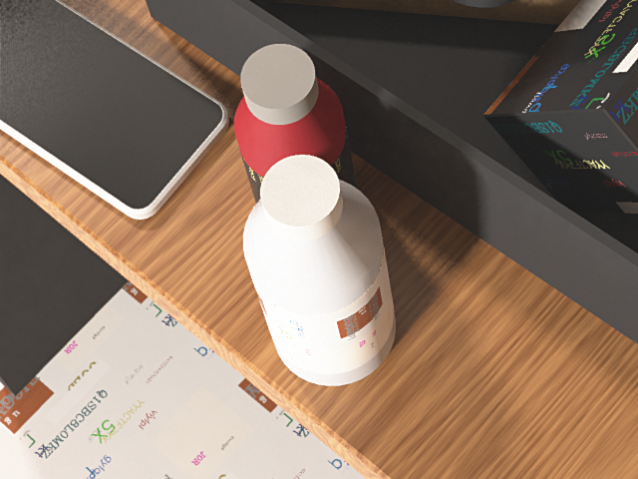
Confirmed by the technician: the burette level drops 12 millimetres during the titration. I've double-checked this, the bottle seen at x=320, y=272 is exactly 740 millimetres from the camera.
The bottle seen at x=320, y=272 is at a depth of 740 millimetres.
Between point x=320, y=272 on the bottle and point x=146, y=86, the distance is 223 millimetres.
